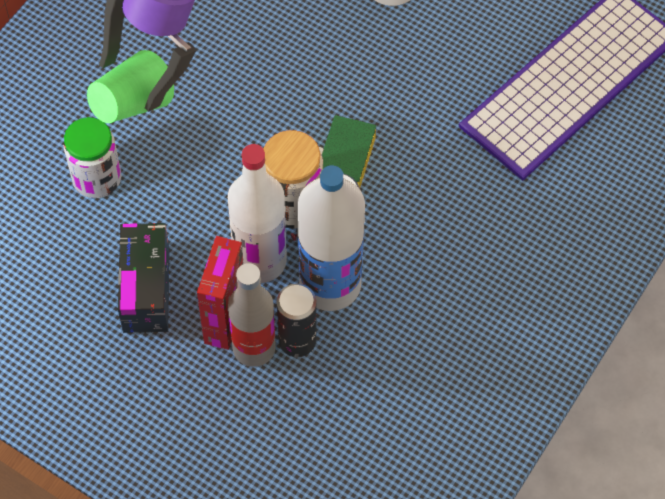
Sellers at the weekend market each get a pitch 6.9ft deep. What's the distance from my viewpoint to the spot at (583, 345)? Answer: 8.1ft.
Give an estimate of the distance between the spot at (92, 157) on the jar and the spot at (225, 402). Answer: 1.3ft.
